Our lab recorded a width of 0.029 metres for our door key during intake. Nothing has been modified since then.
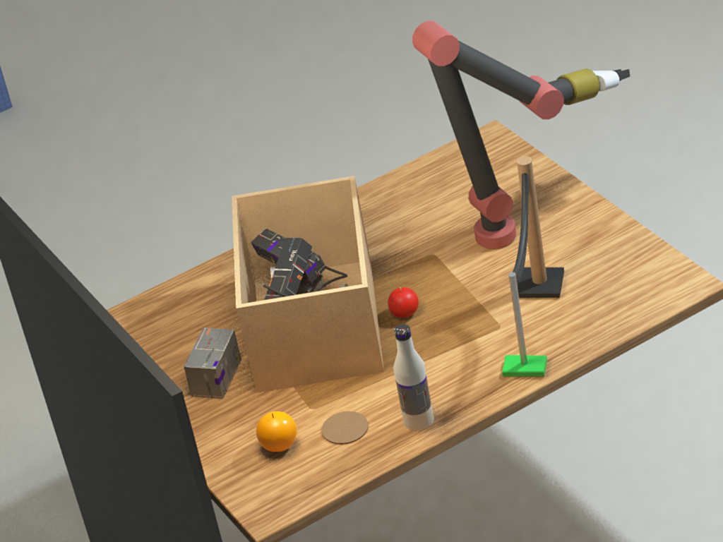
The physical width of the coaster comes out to 0.09 metres.
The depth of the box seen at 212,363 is 4.38 metres.
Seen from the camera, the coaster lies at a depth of 4.28 metres.
